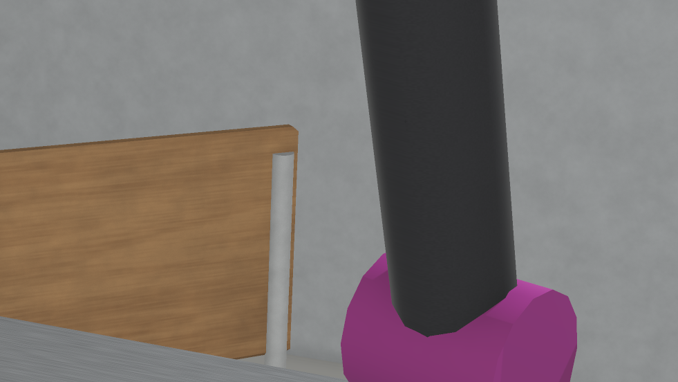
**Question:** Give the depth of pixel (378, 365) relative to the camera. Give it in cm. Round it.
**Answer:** 54 cm

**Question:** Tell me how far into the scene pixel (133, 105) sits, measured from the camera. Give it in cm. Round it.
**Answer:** 318 cm

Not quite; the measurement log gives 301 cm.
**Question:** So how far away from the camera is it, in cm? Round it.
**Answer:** 301 cm

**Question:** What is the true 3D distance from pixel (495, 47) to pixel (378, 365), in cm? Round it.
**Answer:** 12 cm

